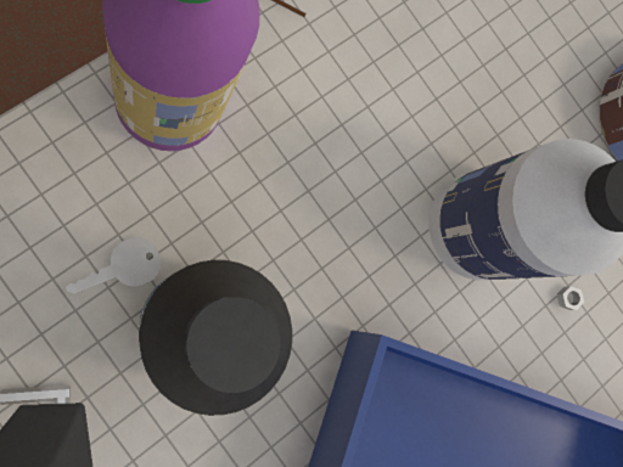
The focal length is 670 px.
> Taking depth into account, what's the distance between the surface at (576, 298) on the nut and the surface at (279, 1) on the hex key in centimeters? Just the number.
25.2
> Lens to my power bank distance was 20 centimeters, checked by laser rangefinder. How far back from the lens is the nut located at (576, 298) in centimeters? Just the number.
41.4
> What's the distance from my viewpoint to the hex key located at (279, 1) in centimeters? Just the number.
38.4
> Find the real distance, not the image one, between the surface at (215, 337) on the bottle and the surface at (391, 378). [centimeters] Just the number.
19
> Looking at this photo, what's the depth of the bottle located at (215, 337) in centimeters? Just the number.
21.1
